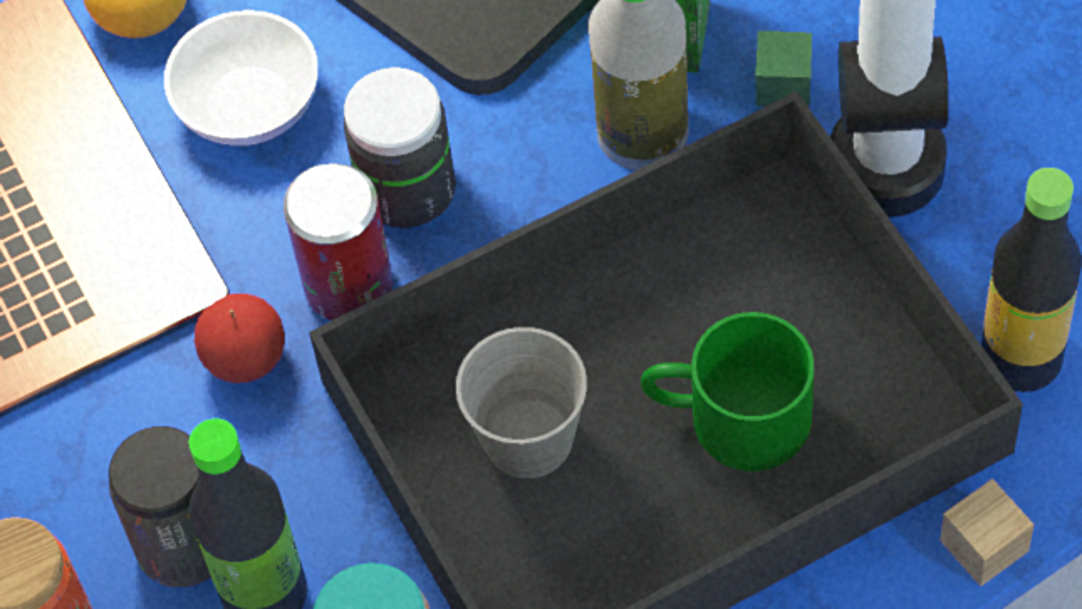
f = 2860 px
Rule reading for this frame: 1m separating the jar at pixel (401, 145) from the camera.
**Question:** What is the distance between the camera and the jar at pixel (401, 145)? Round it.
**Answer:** 1m

